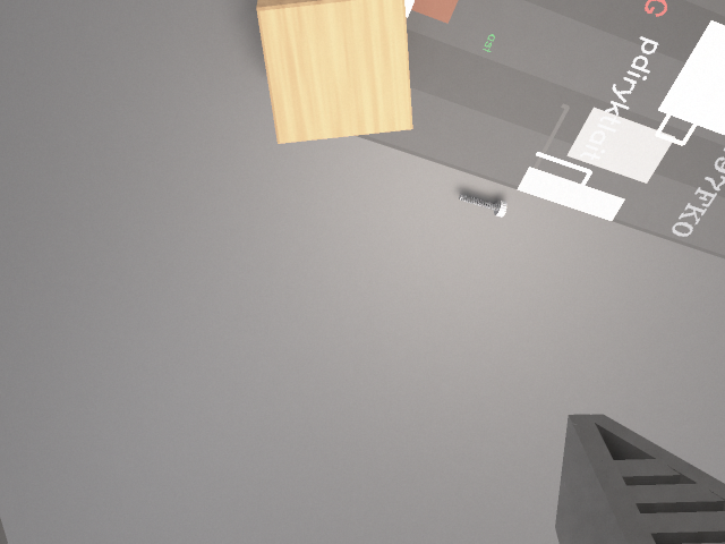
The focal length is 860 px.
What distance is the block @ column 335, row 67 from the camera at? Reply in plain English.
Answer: Looks like 294mm.
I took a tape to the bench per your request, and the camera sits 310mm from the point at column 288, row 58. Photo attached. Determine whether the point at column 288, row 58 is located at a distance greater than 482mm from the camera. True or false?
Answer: False
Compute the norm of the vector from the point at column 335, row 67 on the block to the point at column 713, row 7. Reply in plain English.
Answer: 168mm
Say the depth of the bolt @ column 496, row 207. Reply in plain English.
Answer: Depth: 405mm.
